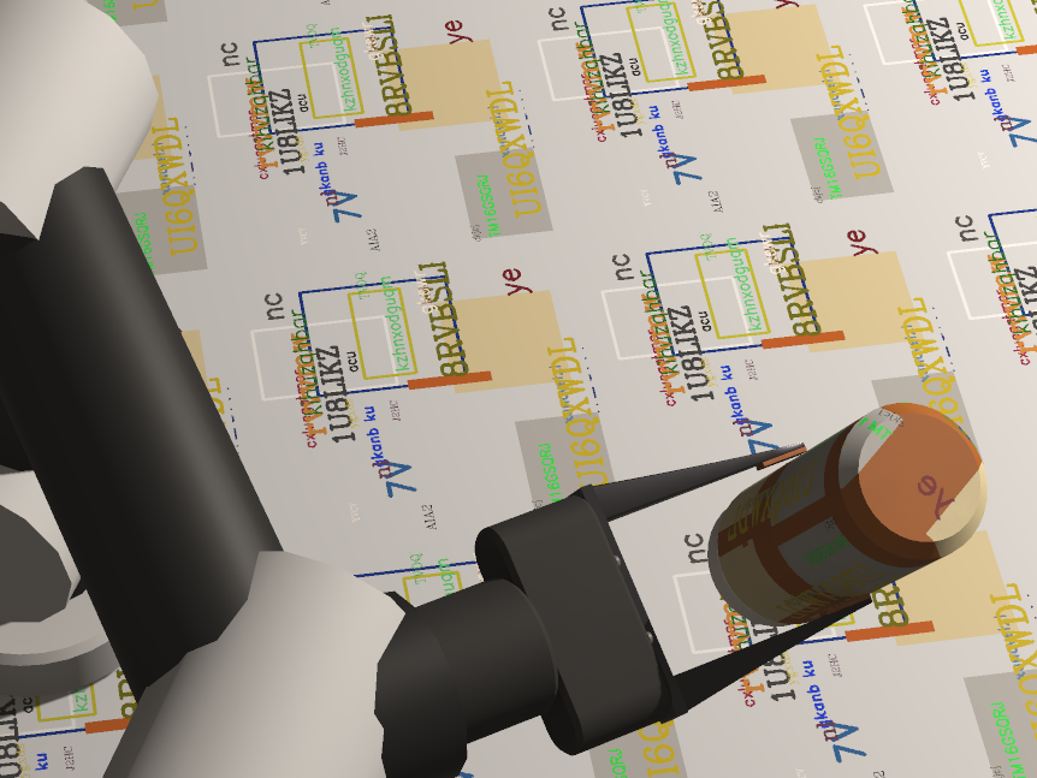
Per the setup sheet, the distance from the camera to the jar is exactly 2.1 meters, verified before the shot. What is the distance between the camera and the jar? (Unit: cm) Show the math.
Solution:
Depth ≈ 210.0 cm (as stated)
There's nothing to calculate: the depth is 210.0 cm.
